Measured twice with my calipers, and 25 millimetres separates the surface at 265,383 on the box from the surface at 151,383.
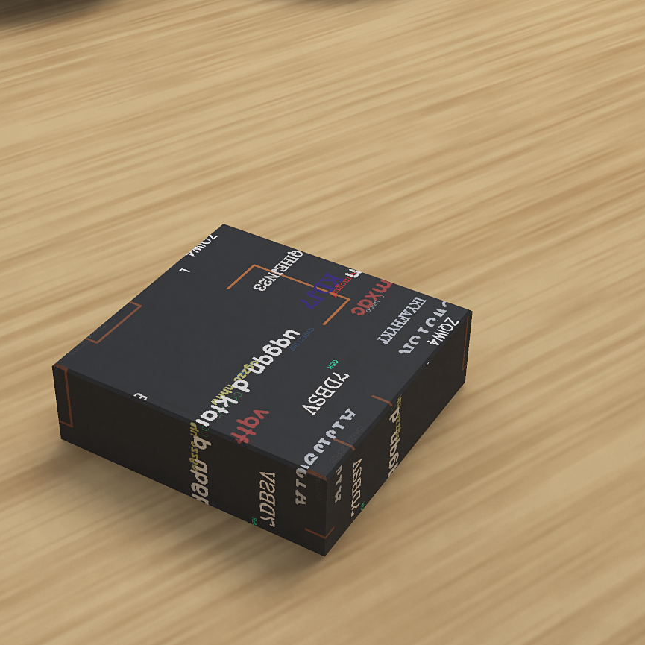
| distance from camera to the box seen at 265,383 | 306 millimetres |
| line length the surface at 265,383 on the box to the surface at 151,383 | 25 millimetres |
